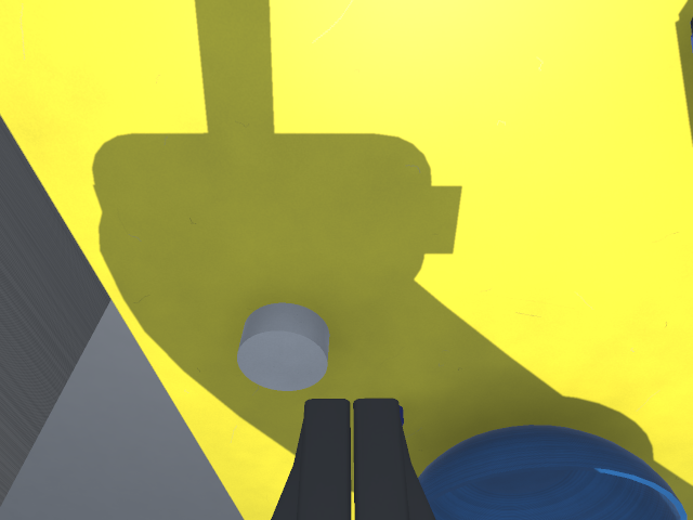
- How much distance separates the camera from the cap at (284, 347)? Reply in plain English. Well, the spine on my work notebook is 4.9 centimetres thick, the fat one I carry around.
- Roughly 24.2 centimetres from the viewpoint.
